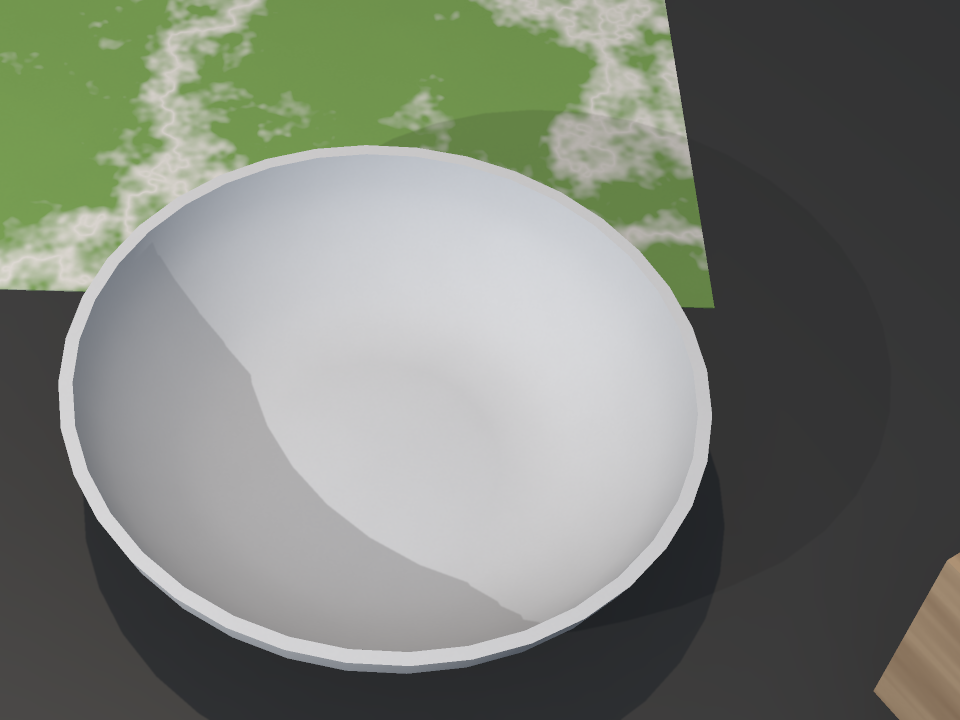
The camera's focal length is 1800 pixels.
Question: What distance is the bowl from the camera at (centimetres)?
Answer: 41.6

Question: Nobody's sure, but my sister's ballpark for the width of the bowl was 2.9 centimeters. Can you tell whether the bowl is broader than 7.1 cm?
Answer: Yes

